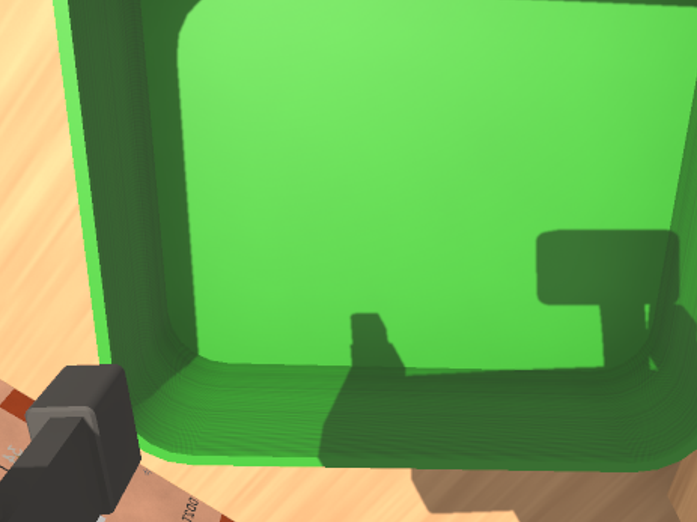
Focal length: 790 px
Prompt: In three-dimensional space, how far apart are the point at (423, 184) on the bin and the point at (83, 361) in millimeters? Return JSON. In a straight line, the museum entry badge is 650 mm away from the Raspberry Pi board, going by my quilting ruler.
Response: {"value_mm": 166}

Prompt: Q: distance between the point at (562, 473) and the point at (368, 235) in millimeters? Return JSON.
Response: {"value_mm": 149}

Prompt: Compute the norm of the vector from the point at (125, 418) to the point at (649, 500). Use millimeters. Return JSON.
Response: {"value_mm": 305}

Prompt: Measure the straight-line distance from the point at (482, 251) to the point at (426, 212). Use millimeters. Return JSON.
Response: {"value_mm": 28}

